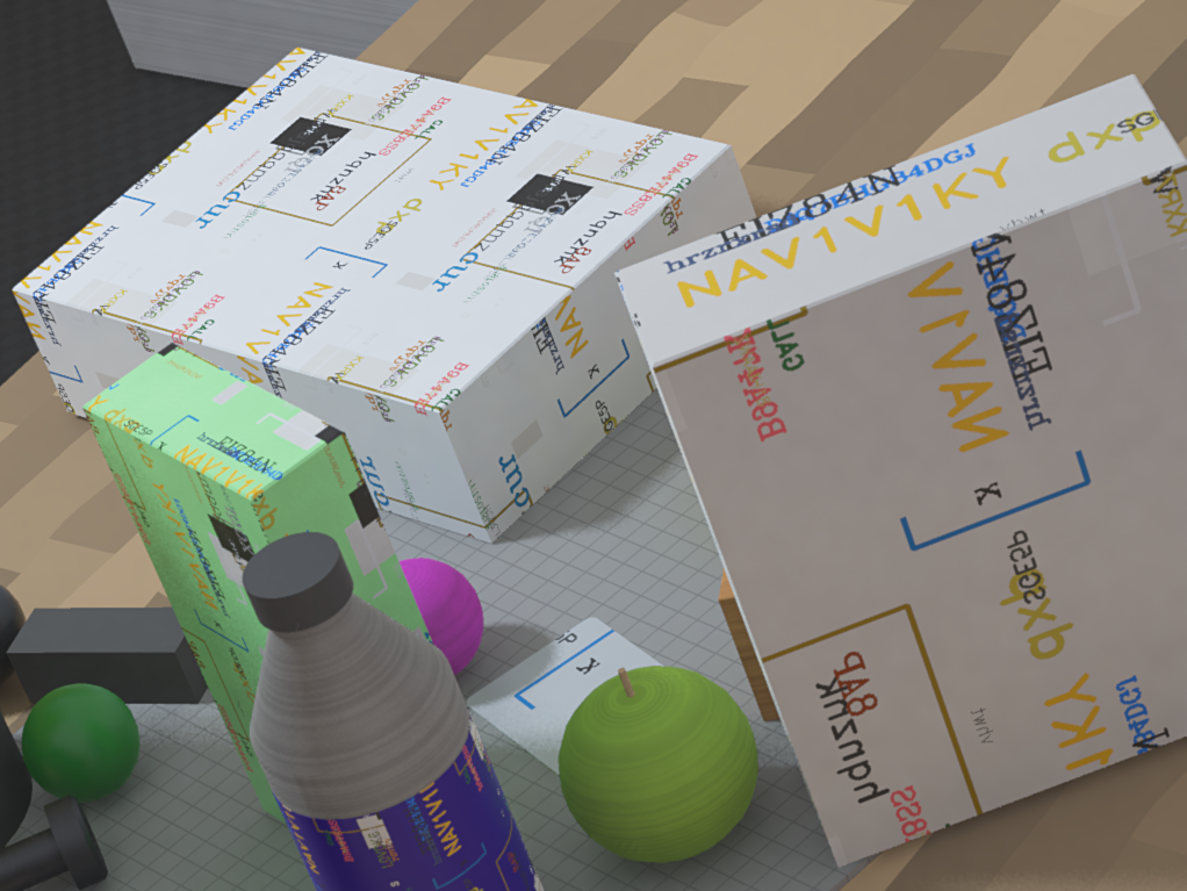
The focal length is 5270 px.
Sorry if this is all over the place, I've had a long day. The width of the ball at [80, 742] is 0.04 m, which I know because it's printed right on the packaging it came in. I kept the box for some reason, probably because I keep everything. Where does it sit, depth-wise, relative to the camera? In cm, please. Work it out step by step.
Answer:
True size: about 4.0 cm (as stated)
Endpoints: (27, 769), (132, 717)
Size in the image = sqrt((132 - 27)^2 + (769 - 717)^2) = 117 px
Depth = focal length * true size / size in the image = 5270 * 4.0 / 117 = 180.2 cm
